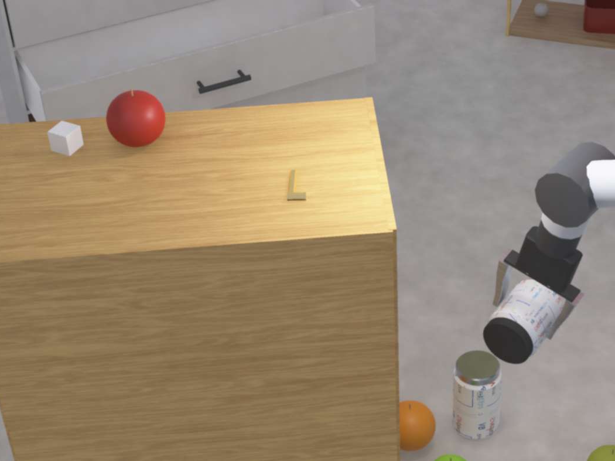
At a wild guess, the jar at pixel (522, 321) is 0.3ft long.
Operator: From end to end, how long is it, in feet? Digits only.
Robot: 0.4
